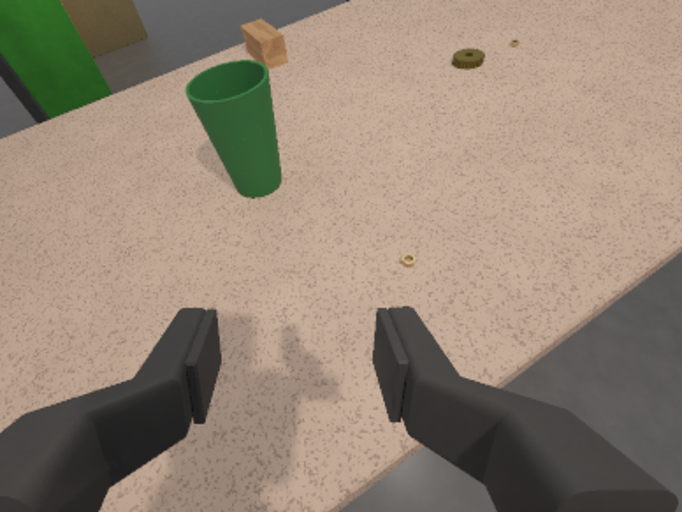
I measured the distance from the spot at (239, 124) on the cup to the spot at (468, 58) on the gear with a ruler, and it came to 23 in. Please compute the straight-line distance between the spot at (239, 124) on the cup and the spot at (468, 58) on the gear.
23 in
